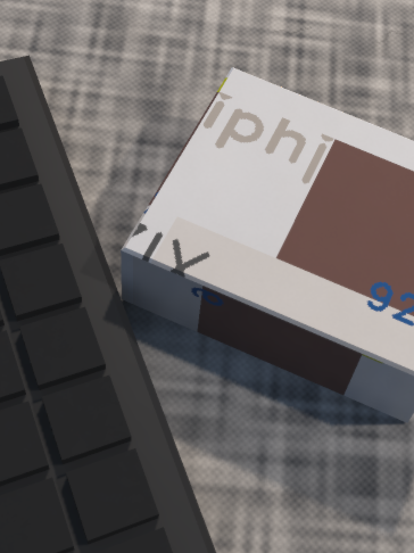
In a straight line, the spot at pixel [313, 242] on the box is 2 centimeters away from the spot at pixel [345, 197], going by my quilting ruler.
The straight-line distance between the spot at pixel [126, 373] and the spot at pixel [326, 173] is 8.7 centimeters.
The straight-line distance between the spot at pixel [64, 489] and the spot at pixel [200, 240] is 7.9 centimeters.
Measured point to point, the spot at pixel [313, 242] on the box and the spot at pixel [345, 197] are 2 centimeters apart.
